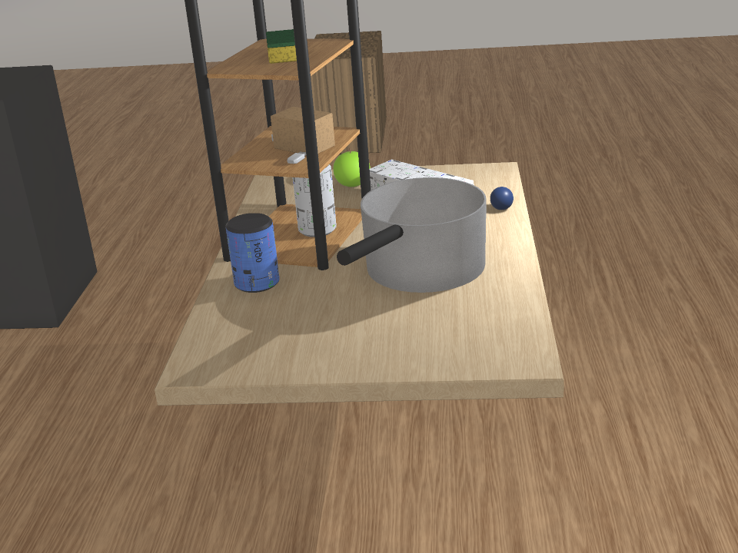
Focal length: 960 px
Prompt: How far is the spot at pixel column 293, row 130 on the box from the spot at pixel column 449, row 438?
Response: Close to 4 feet.

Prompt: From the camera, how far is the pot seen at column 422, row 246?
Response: Roughly 5 feet from the viewpoint.

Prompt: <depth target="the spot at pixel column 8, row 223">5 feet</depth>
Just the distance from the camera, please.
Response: Depth: 5 feet.

